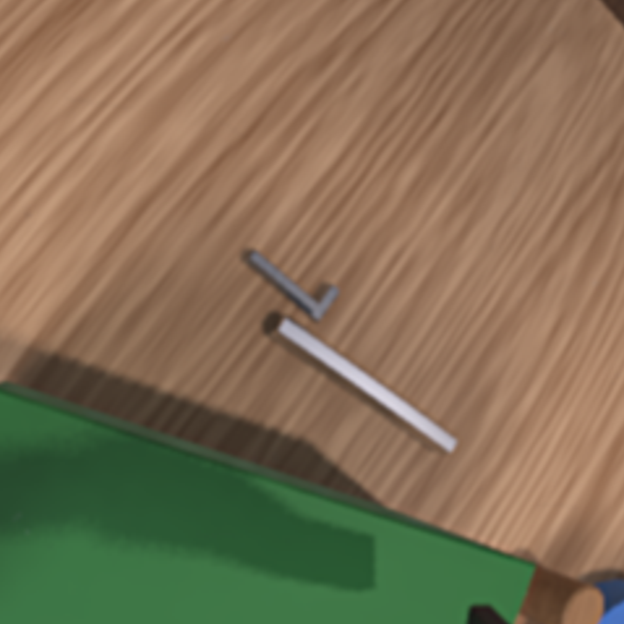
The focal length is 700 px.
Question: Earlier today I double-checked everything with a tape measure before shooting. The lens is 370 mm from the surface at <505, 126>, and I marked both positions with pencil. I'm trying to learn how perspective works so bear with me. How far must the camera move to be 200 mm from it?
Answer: 170 mm

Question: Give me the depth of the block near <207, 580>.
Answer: about 177 mm

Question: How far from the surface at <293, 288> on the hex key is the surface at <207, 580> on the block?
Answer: about 156 mm

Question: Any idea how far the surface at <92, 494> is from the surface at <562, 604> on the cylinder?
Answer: about 249 mm

